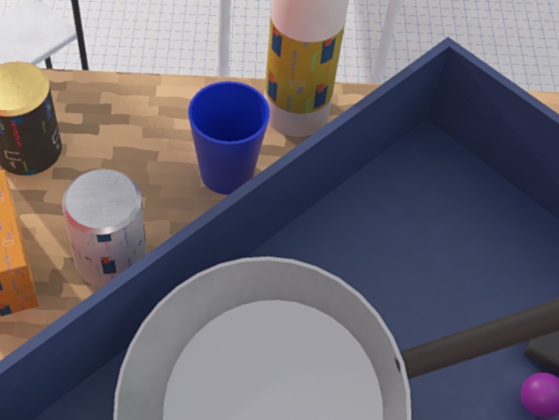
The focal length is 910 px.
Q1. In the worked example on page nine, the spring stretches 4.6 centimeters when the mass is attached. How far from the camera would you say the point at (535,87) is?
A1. 232 centimeters.

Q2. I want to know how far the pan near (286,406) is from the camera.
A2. 74.4 centimeters.

